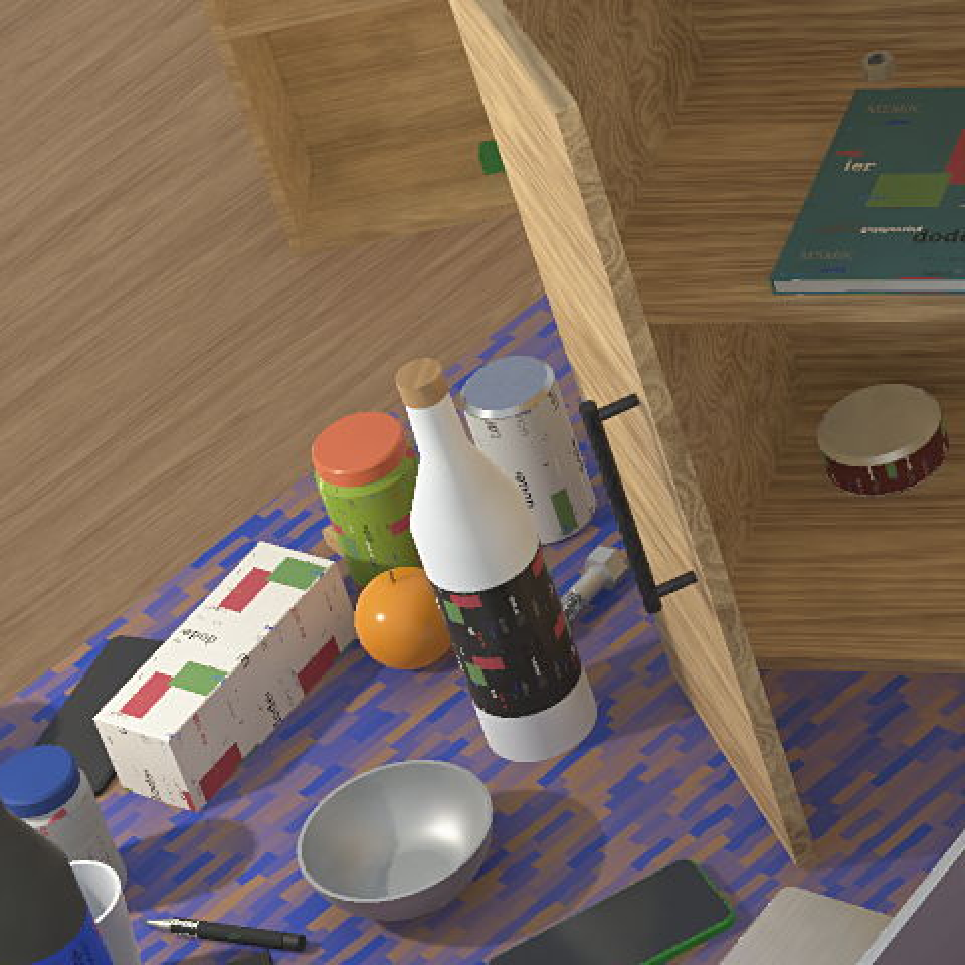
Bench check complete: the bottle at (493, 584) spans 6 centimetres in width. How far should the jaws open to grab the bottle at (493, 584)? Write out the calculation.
Real size = 6.0 cm (as stated)
Answer: 6.0 cm
